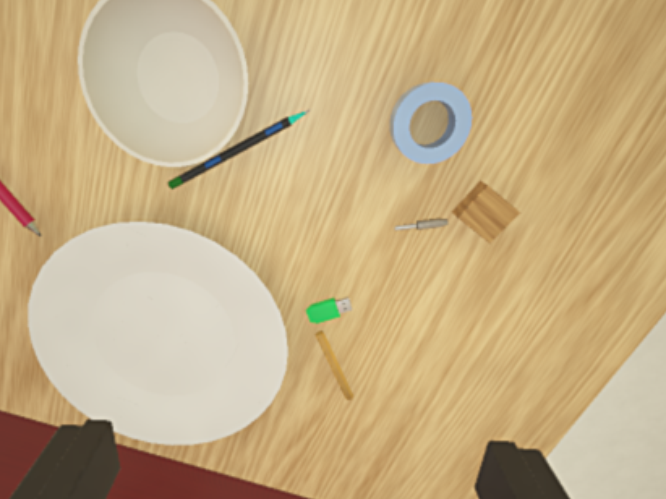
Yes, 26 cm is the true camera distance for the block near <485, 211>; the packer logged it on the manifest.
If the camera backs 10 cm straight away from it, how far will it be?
36 cm
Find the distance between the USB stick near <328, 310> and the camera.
28.4 cm
